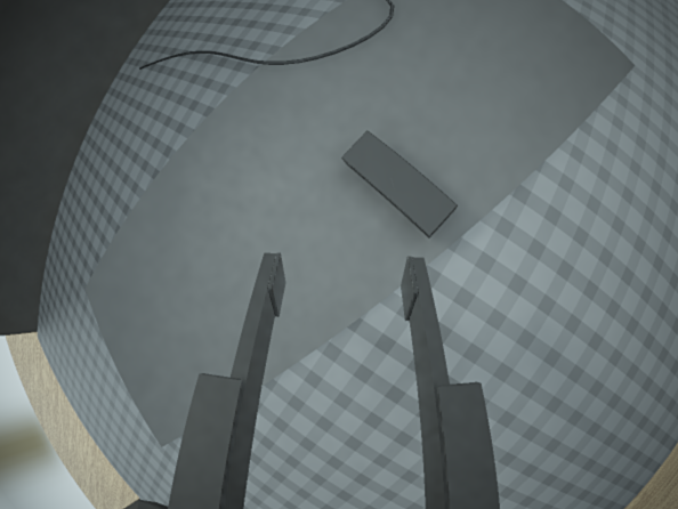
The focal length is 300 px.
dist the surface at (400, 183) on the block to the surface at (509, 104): 0.113 metres
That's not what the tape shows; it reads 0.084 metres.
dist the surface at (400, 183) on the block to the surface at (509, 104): 0.084 metres
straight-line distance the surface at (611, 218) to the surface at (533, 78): 0.094 metres
